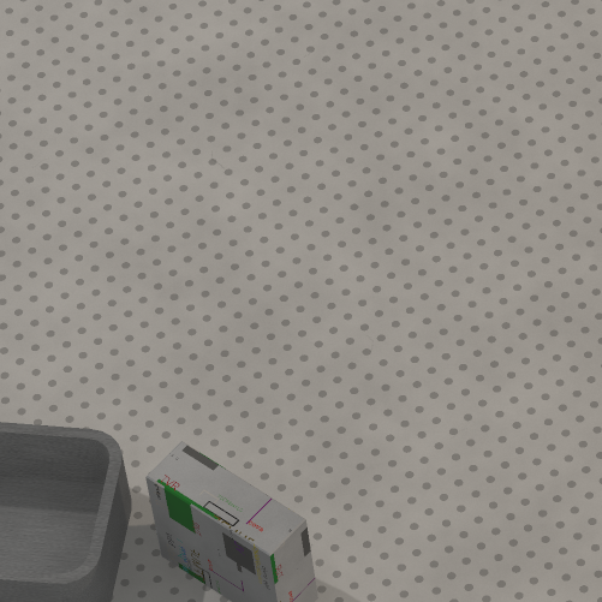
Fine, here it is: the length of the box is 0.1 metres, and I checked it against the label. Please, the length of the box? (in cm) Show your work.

True size = 10.0 cm (given)
There's nothing to calculate: the length is 10.0 cm.
